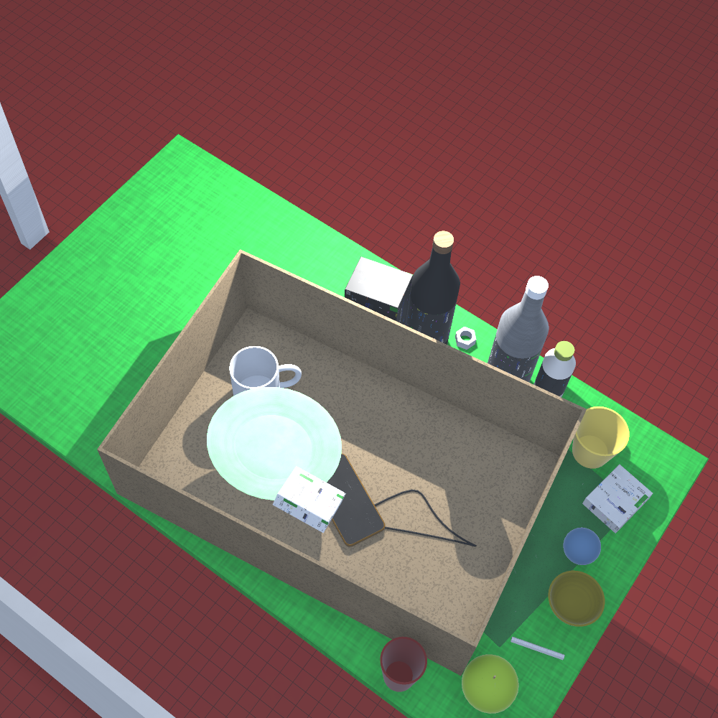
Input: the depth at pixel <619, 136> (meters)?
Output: roughly 2.99 meters
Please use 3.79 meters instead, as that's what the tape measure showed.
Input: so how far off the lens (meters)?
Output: 3.79 meters
